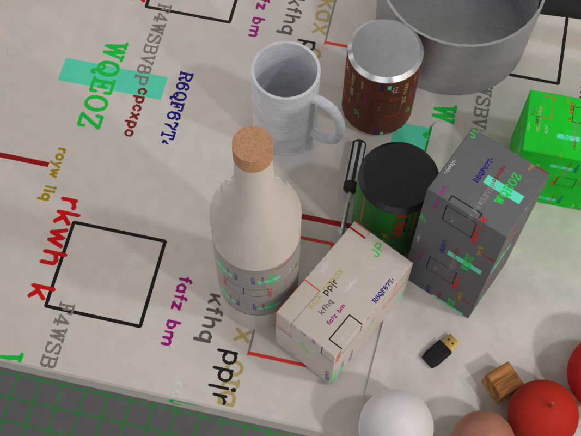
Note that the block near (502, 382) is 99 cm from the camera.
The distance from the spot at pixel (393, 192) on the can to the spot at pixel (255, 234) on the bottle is 18 cm.
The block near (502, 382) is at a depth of 99 cm.
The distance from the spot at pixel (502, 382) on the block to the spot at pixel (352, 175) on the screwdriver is 26 cm.
